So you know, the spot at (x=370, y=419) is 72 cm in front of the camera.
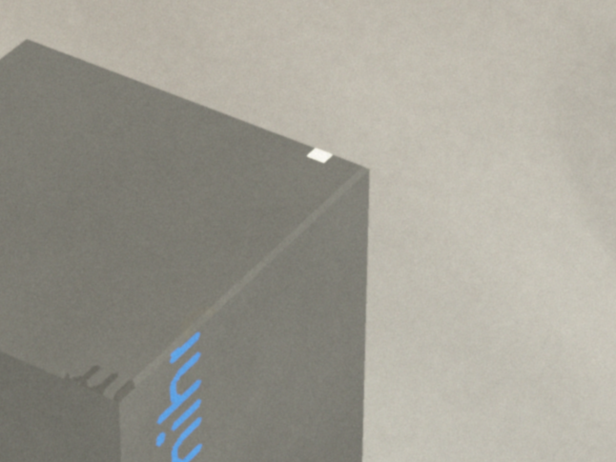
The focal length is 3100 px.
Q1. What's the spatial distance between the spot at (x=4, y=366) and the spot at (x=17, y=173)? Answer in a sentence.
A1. I get 4 cm.

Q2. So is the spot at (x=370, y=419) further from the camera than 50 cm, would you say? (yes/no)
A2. yes

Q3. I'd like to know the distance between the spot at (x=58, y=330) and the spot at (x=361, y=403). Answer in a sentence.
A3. It comes to 8 cm.

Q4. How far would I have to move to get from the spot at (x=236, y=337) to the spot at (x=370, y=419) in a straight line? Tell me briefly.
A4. Straight line: 26 cm.

